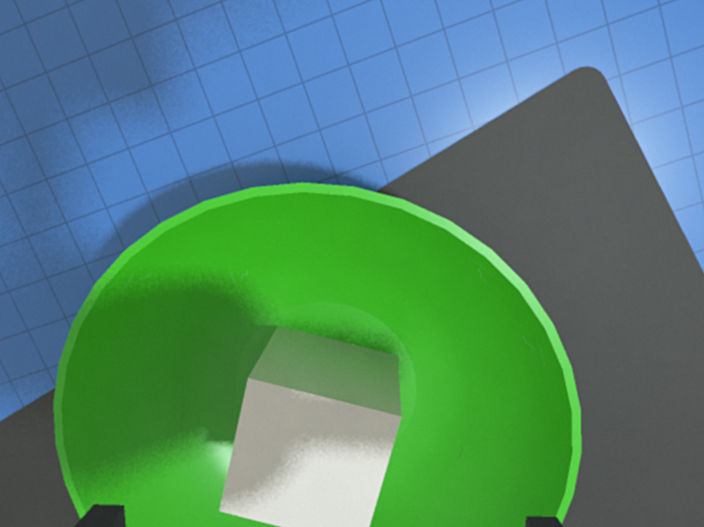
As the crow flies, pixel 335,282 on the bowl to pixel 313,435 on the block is 67 mm.
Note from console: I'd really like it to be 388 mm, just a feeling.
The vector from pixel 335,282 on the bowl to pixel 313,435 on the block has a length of 67 mm.
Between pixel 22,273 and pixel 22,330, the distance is 28 mm.
